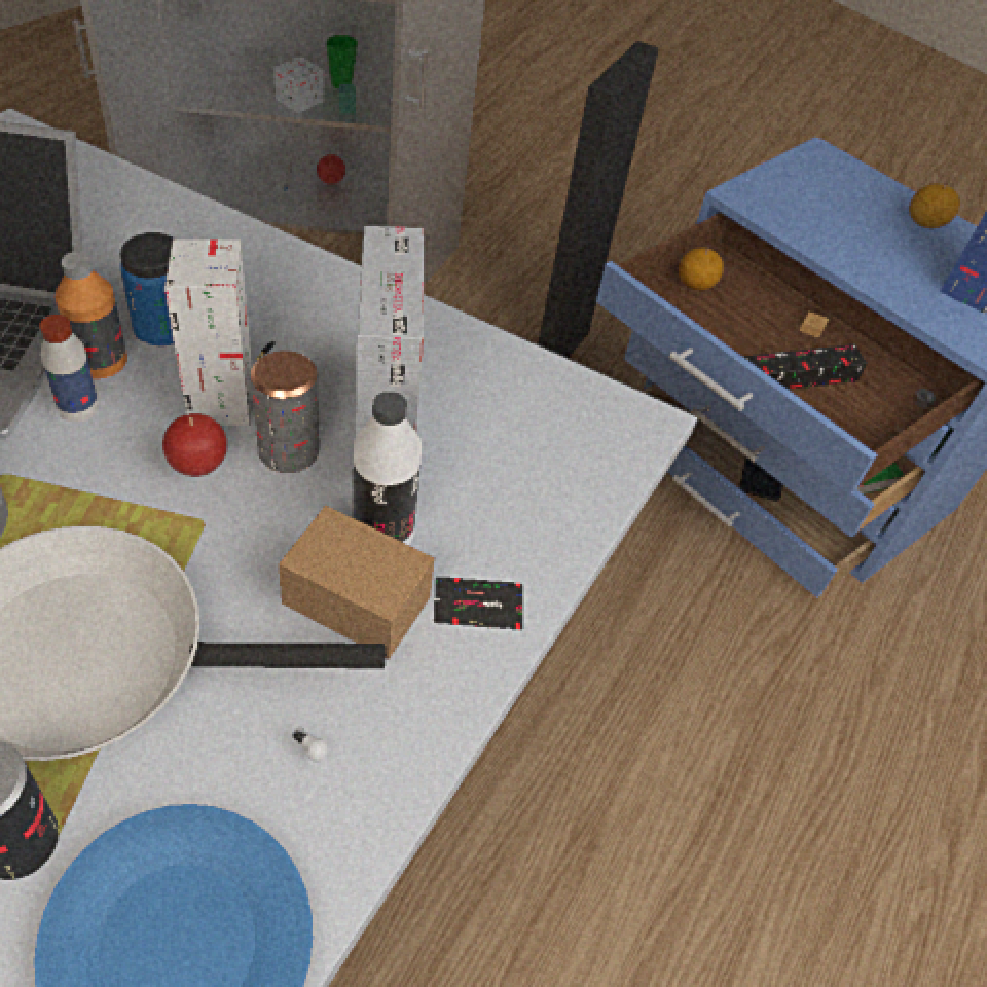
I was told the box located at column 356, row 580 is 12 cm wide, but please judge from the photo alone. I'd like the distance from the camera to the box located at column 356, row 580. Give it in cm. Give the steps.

Real span: about 13.0 cm
Edge pixels: (292, 547), (418, 612)
Span in the image = sqrt((418 - 292)^2 + (612 - 547)^2) = 142 px
Focal length: about 1030 px
Distance from the camera = focal length * real span / span in the image = 1030 * 13.0 / 142 = 94.3 cm
